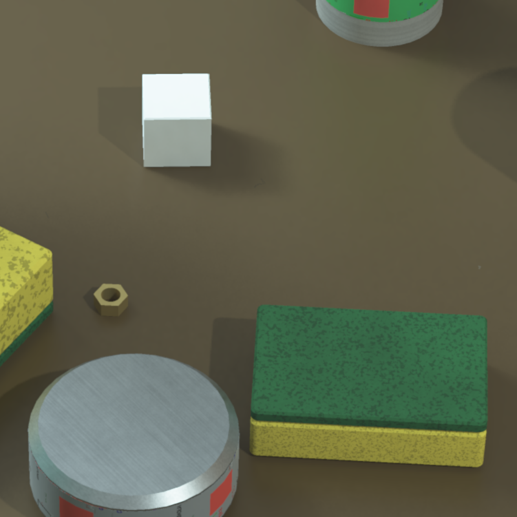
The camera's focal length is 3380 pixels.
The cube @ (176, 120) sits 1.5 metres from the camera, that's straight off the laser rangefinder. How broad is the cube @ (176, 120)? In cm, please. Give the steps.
Distance: about 150.0 cm (from the question)
Edges: (143, 120), (211, 120)
Apparent span = 211 - 143 = 68 px
Physical span = distance * apparent span / focal length = 150.0 * 68 / 3380 = 3.0 cm
